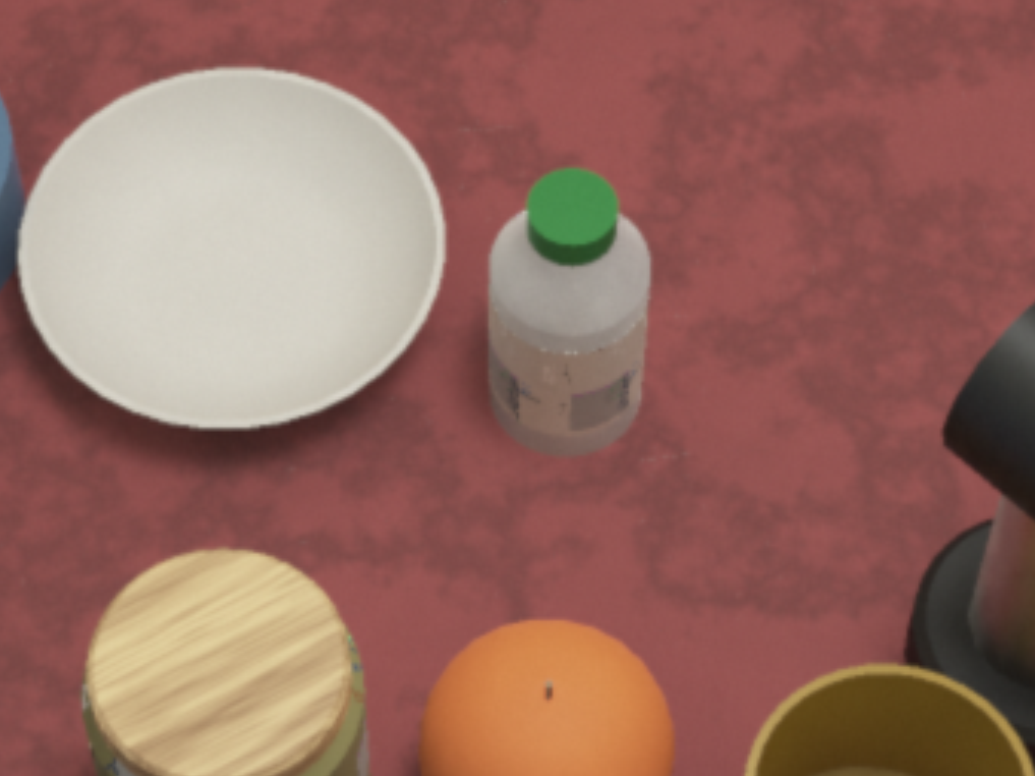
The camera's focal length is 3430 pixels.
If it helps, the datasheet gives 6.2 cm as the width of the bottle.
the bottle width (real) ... 6.2 cm.
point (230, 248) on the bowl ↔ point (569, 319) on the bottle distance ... 20 cm.
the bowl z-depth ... 148.5 cm.
